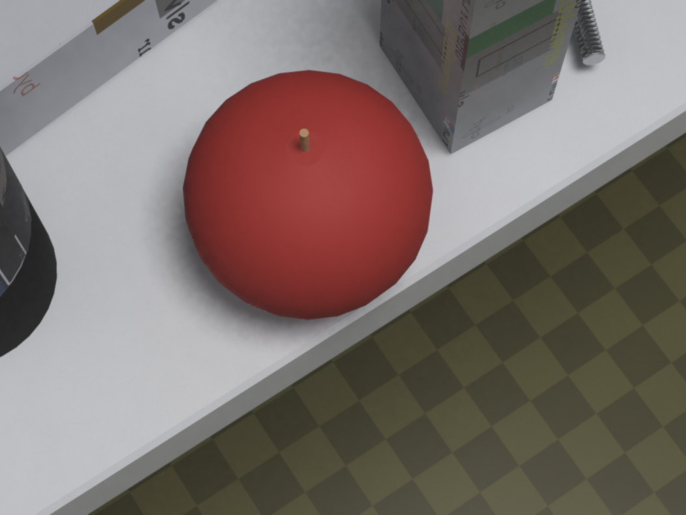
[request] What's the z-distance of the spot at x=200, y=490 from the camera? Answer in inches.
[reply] 41.4in
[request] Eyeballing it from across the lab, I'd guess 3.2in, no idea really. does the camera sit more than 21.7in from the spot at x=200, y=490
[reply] Yep
